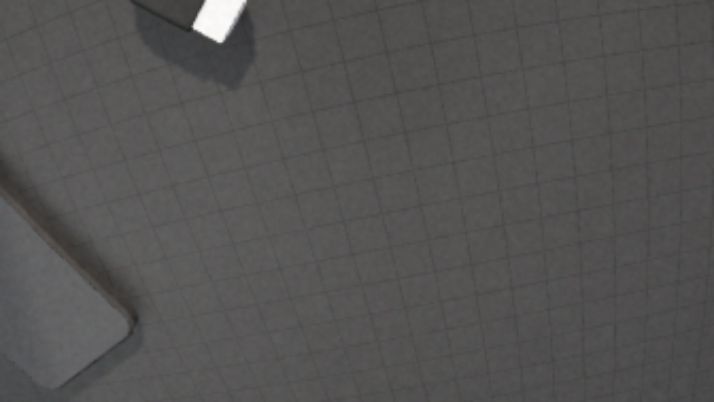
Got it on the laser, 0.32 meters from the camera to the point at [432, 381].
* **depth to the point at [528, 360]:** 0.31 meters.
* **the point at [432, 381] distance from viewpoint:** 0.32 meters.
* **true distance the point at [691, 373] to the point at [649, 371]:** 0.03 meters.
